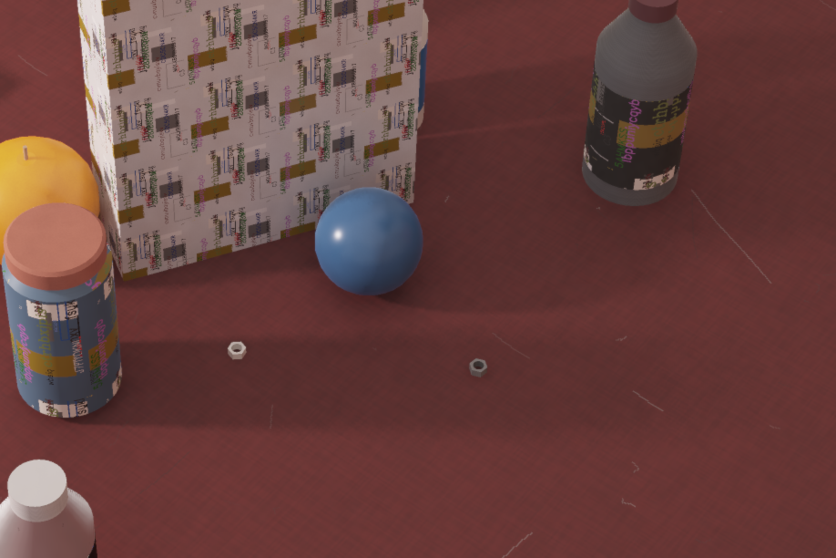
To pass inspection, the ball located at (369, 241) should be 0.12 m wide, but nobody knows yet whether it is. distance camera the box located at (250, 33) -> About 1.36 m.
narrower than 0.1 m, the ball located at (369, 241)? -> Yes
